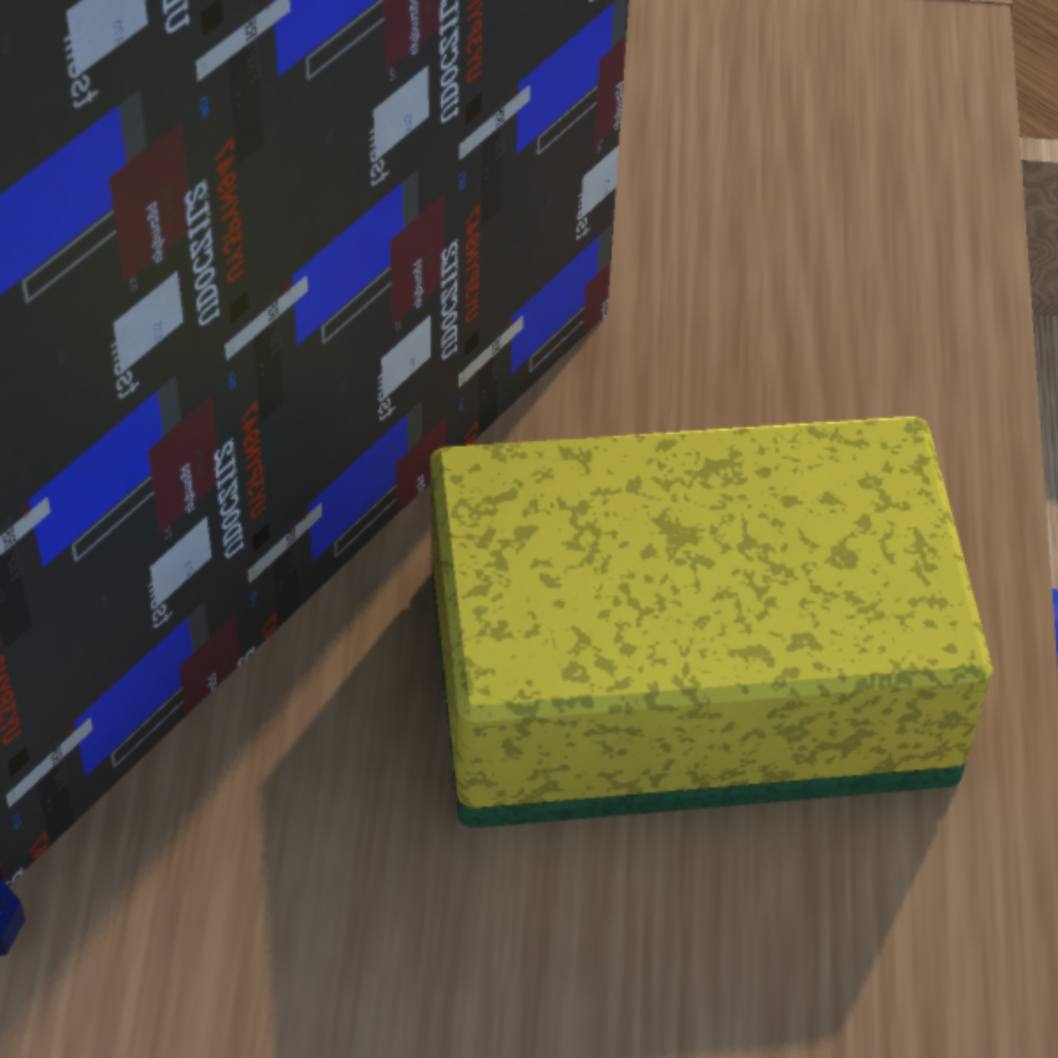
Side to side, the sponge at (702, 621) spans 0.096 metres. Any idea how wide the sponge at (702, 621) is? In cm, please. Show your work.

Actual span ≈ 9.6 cm (as stated)
There's nothing to calculate: the width is 9.6 cm.
